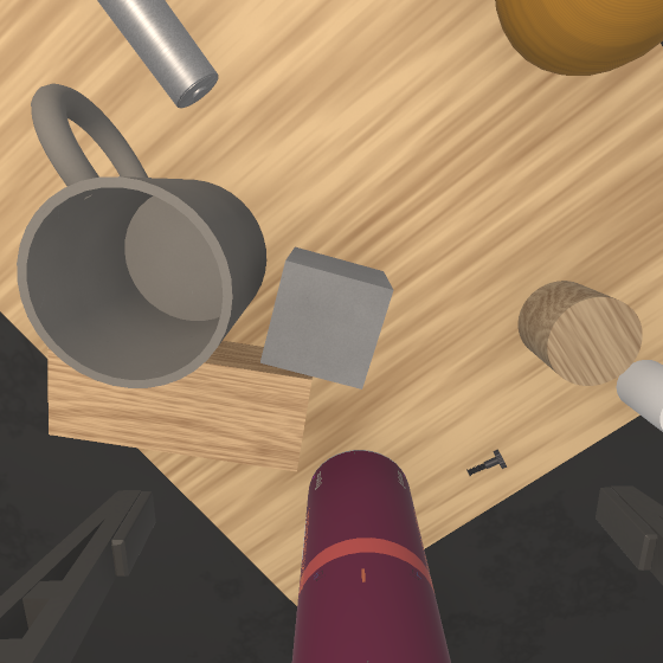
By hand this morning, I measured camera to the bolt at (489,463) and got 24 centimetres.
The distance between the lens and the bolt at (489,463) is 24 centimetres.
